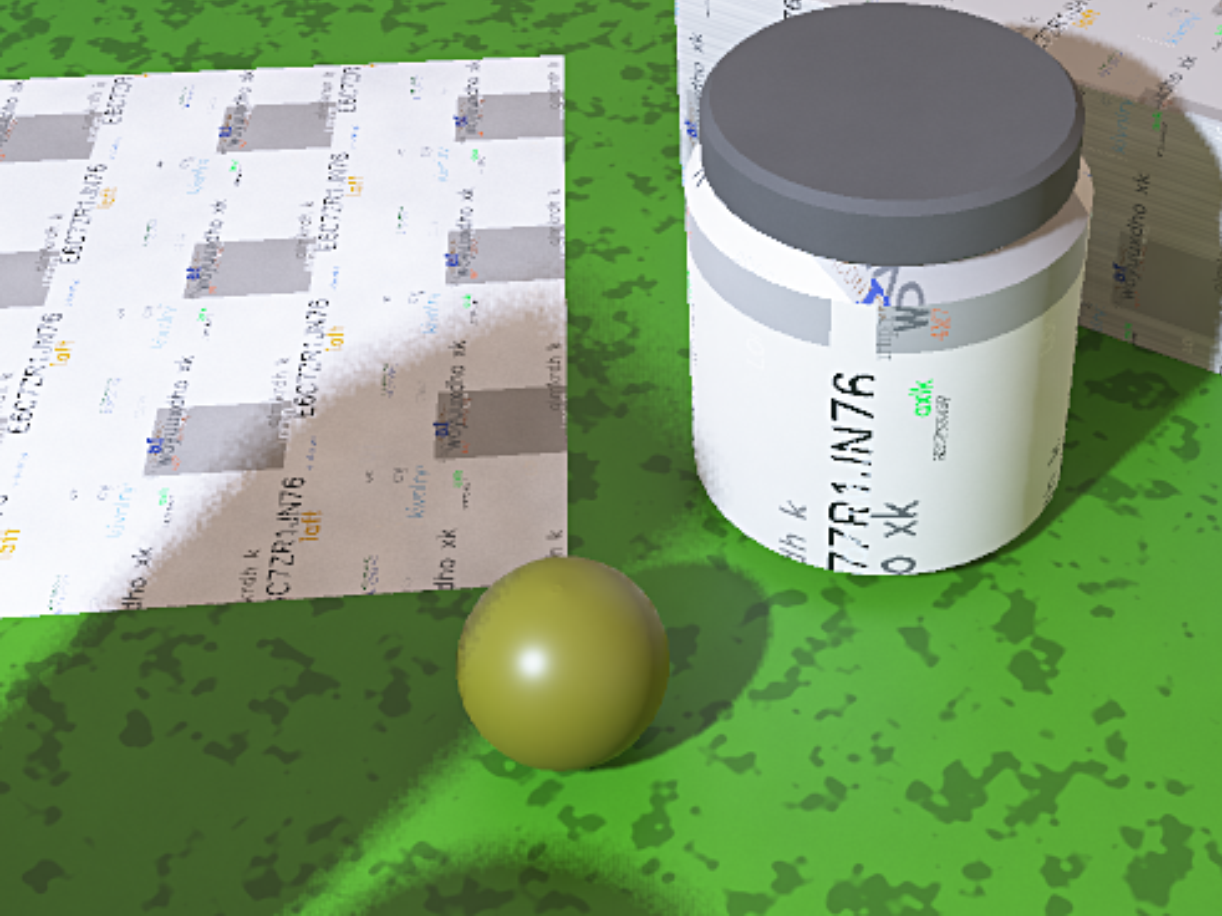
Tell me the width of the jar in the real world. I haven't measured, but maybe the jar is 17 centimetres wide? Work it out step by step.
Depth ≈ 40.4 cm
Edges: (690, 288), (1081, 288)
Apparent span = 1081 - 690 = 391 px
Focal length ≈ 2050 px
Physical span = depth * apparent span / focal length = 40.4 * 391 / 2050 = 7.7 cm
